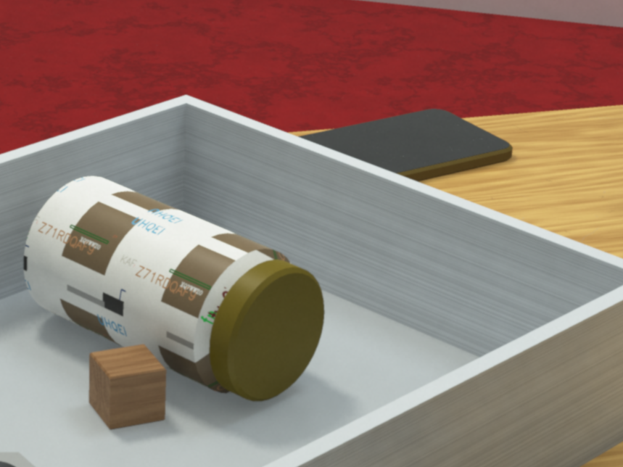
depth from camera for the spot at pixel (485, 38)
175.9 inches.
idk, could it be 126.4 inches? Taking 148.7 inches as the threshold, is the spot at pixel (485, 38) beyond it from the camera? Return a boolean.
True
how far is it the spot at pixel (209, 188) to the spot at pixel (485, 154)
8 inches.
